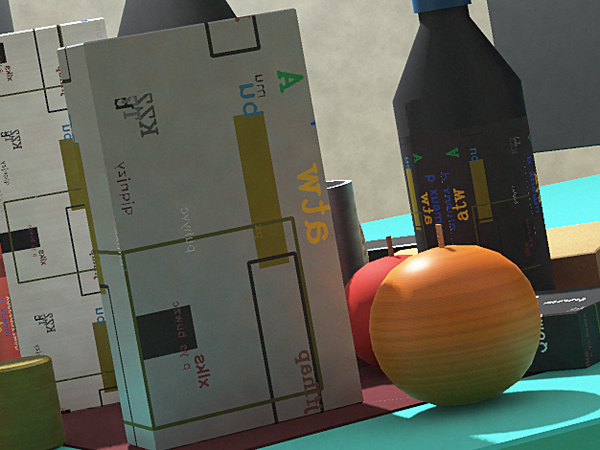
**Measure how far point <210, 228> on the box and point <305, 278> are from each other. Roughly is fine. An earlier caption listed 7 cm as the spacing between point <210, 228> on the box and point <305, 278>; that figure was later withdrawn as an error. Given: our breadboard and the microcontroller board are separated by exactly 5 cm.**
5 cm

